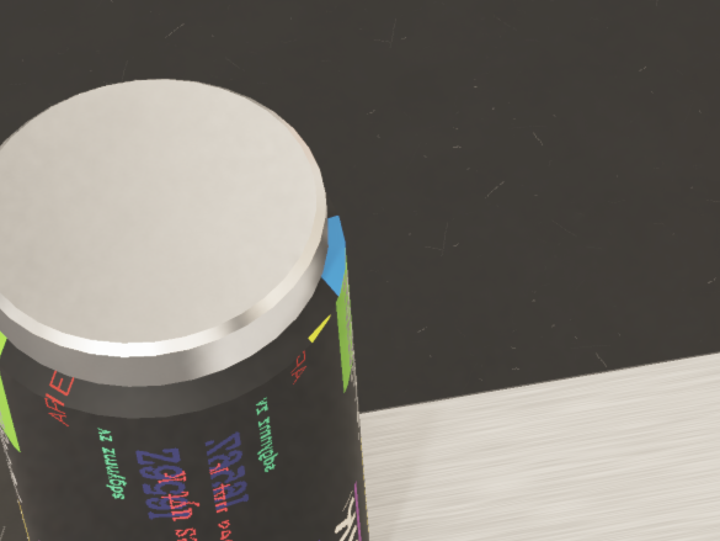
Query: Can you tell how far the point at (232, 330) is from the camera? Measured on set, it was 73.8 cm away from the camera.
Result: 73.8 cm
